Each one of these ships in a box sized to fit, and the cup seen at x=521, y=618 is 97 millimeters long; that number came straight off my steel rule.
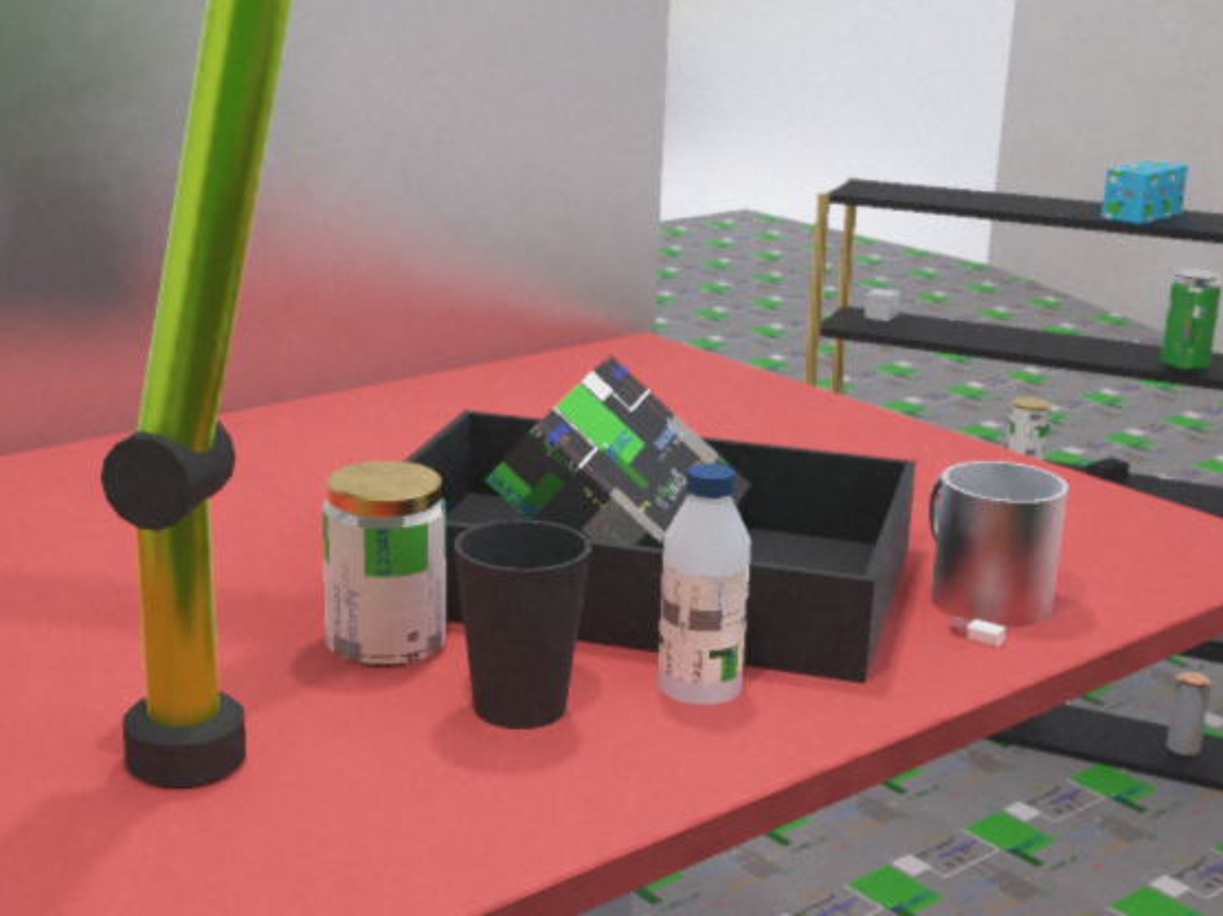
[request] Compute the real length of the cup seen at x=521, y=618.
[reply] 97 millimeters
